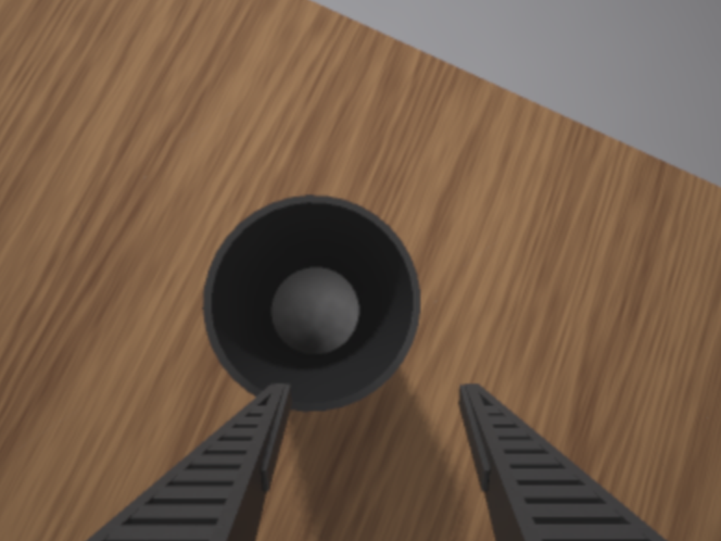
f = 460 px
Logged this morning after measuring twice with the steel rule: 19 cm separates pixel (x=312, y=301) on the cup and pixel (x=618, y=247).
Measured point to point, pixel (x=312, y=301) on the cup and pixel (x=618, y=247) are 19 cm apart.
